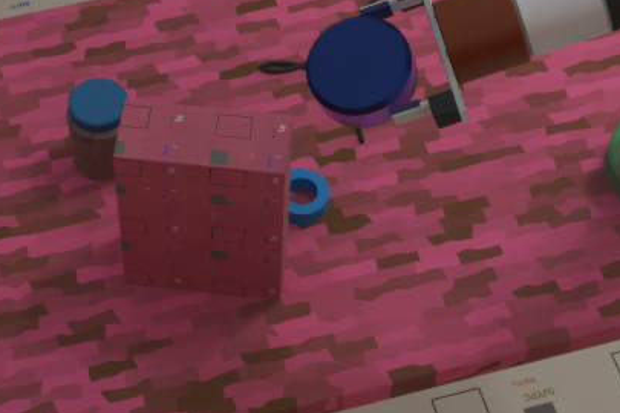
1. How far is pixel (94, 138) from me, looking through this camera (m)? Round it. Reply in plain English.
Pixel (94, 138) has a depth from the camera of 1.7 metres.
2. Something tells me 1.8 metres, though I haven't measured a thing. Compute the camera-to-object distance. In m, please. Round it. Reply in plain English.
Pixel (94, 138) is at a depth of 1.7 metres.
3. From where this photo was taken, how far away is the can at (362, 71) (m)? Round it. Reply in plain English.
The can at (362, 71) is at a depth of 1.4 metres.
